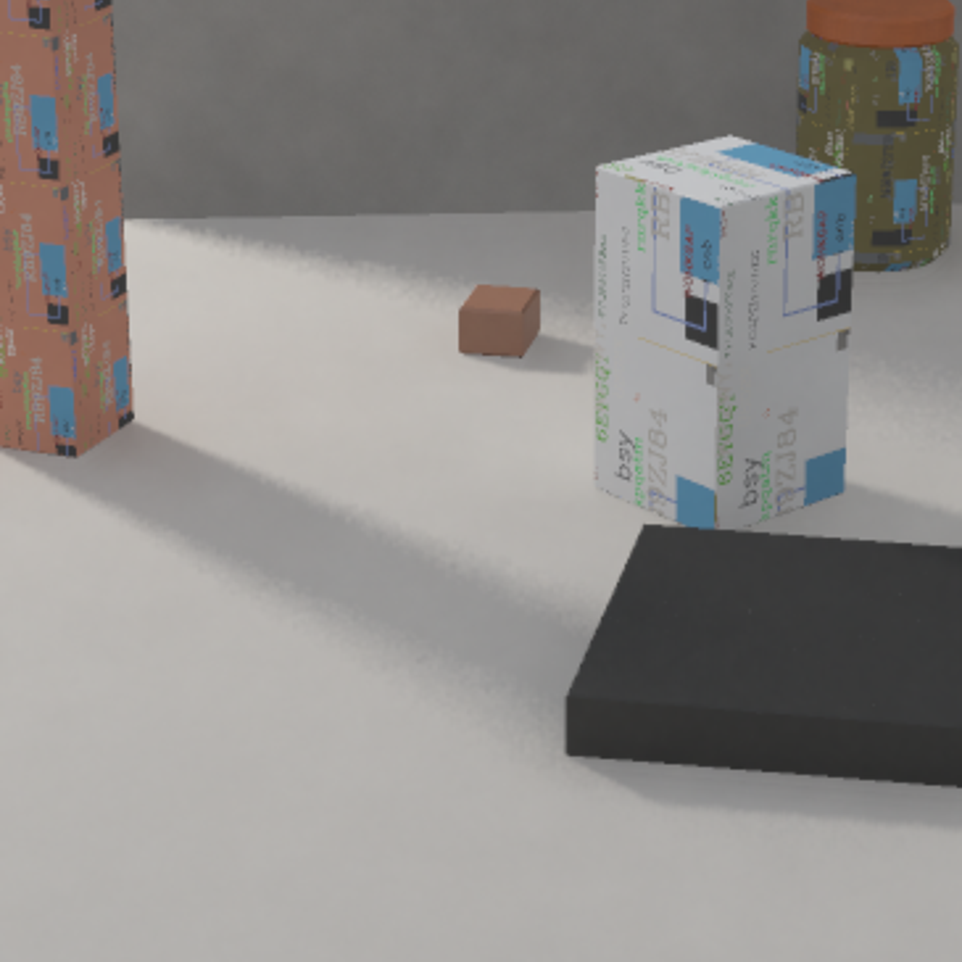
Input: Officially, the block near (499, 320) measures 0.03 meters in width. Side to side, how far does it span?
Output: 0.03 meters
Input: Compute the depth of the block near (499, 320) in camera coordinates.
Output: 1.14 meters
